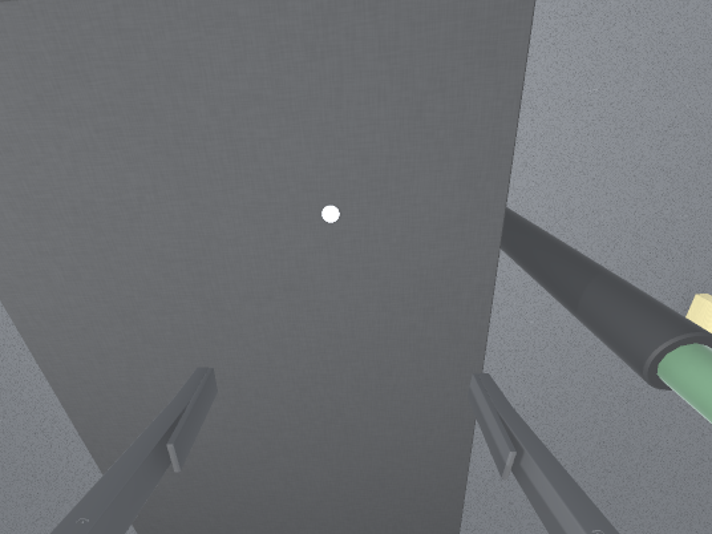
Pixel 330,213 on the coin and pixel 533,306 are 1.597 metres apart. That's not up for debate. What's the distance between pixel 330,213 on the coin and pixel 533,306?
1.597 metres
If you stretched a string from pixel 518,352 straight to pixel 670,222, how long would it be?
0.89 metres
